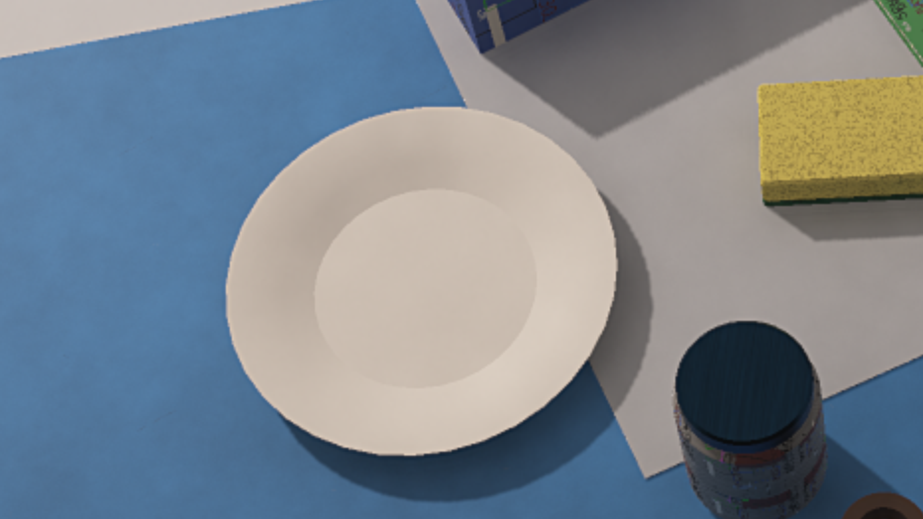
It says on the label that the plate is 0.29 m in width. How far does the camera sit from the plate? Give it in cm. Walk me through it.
True size: about 29.0 cm (your figure)
Edge pixels: (243, 361), (602, 198)
Apparent size = sqrt((602 - 243)^2 + (361 - 198)^2) = 394 px
Focal length: about 2610 px
Distance from the camera = focal length * true size / apparent size = 2610 * 29.0 / 394 = 192.1 cm
